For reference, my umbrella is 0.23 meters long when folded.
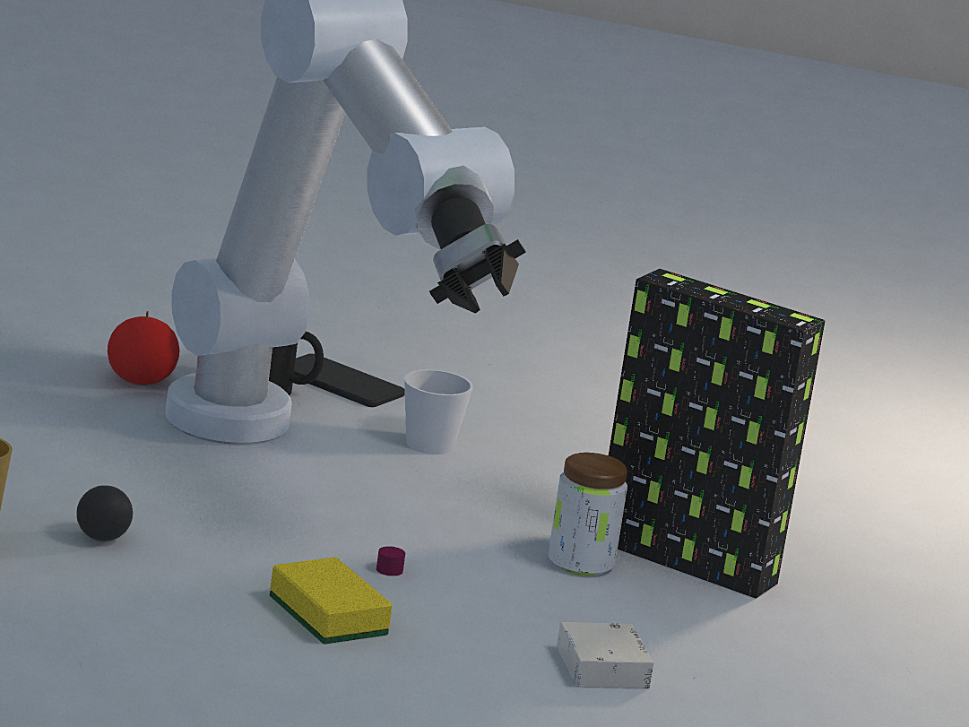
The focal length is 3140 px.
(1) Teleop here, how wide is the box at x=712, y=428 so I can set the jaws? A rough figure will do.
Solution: 0.2 meters
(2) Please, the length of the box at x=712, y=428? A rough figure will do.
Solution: 0.3 meters
